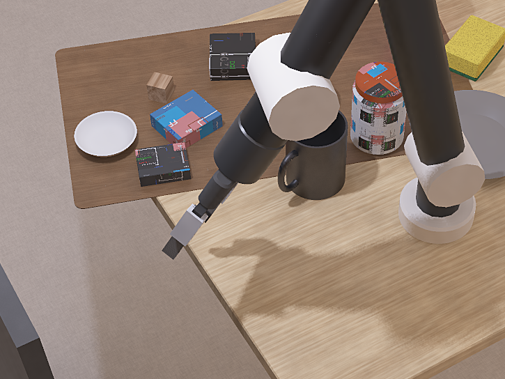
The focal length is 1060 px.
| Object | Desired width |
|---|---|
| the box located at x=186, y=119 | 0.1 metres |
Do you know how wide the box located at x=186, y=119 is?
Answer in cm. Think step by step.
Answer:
Distance ≈ 161.2 cm
Opposite edges: (161, 135), (211, 105)
Size in pixels = √((211 − 161)² + (135 − 105)²) = 58 px
Actual size = distance × size in pixels ÷ focal length = 161.2 × 58 ÷ 1060 = 8.8 cm
